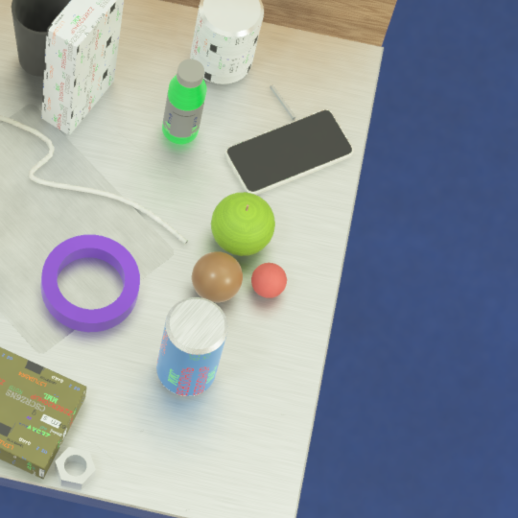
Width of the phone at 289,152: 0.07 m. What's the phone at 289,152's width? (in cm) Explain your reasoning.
Physical size = 7.0 cm (given)
There's nothing to calculate: the width is 7.0 cm.
